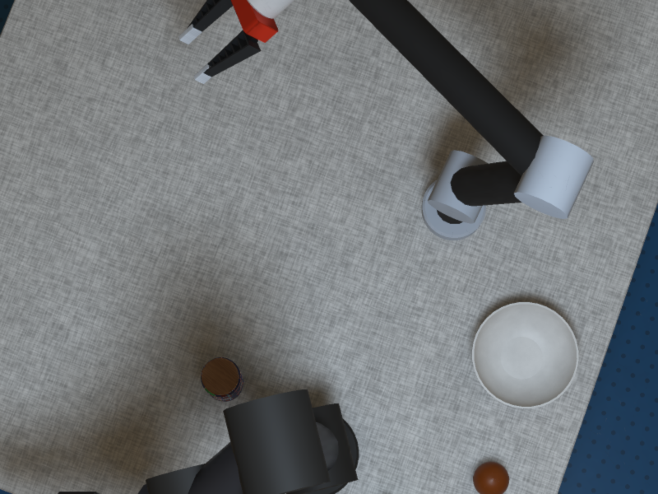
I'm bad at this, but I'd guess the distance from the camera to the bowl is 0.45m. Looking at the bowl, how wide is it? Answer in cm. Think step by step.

Distance from the camera ~ 280.0 cm
Opposite edges: (472, 355), (577, 355)
Apparent size = 577 - 472 = 105 px
Focal length ~ 1780 px
True size = distance from the camera * apparent size / focal length = 280.0 * 105 / 1780 = 16.5 cm
